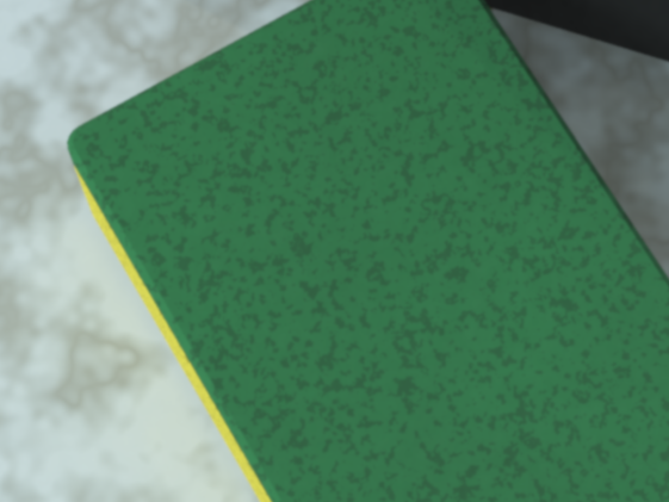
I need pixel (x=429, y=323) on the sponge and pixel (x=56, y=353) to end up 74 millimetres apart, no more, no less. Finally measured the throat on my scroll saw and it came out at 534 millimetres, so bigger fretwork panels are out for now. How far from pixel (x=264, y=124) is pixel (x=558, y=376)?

~58 millimetres

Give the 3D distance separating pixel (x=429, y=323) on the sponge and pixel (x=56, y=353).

~65 millimetres

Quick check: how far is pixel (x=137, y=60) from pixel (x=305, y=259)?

~61 millimetres

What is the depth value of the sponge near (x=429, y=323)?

~378 millimetres

